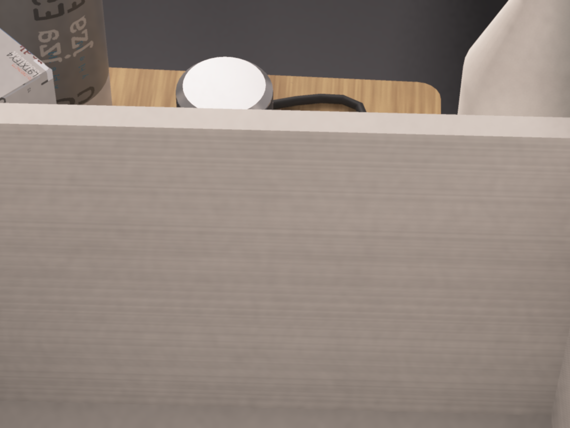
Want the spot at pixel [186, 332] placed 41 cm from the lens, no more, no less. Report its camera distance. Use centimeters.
87.3
